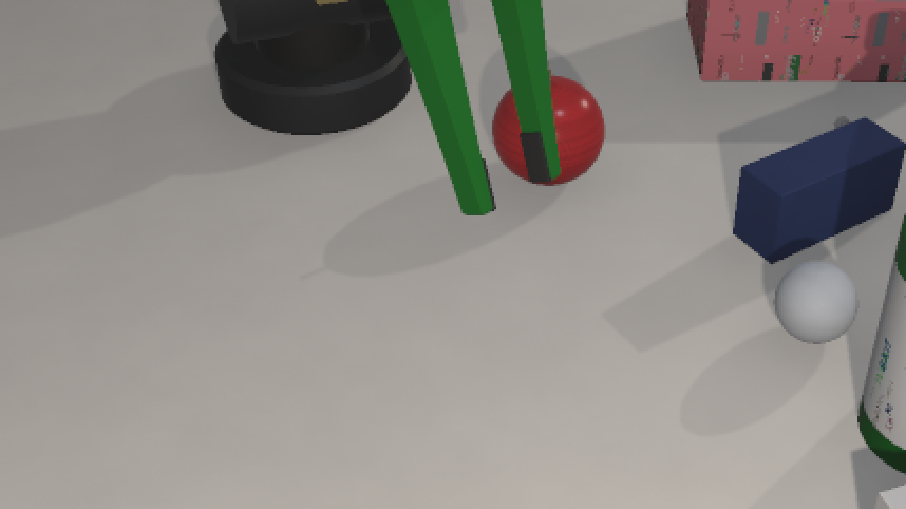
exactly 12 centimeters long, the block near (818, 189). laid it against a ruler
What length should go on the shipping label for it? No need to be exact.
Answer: 12 centimeters
